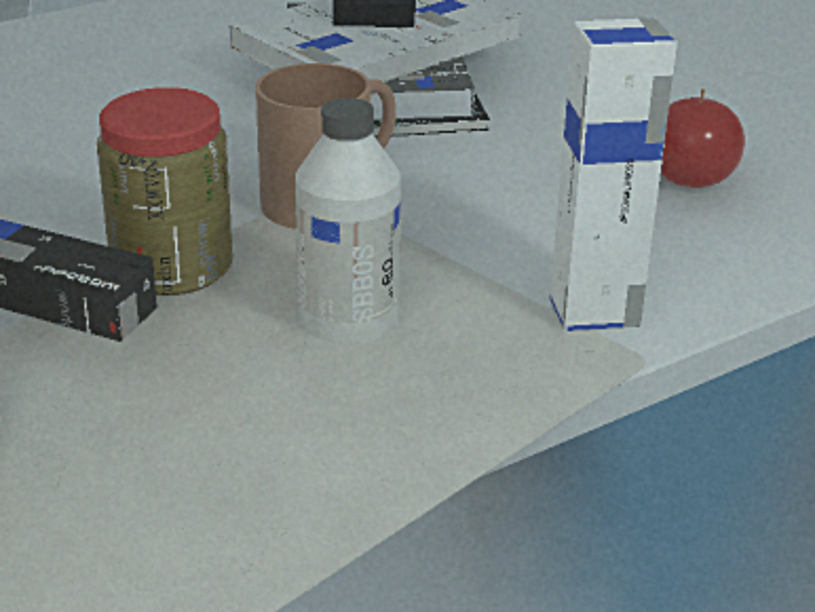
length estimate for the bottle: 5.8 in
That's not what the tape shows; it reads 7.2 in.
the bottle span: 7.2 in
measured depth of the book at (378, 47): 52.5 in
